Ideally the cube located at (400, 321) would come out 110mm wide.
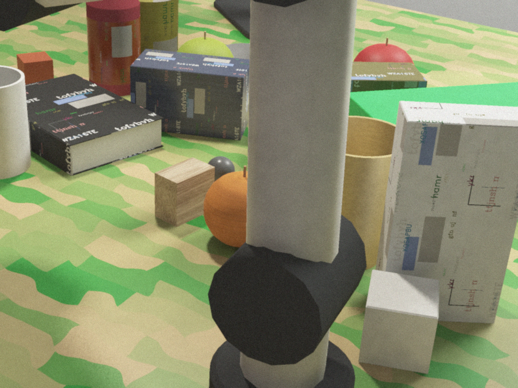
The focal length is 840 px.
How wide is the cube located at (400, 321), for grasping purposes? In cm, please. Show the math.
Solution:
Depth ≈ 59.5 cm
Opposite edges: (364, 315), (436, 327)
Size in pixels = √((436 - 364)² + (327 - 315)²) = 73 px
Actual size = depth · size in pixels / focal length = 59.5 · 73 / 840 = 5.2 cm
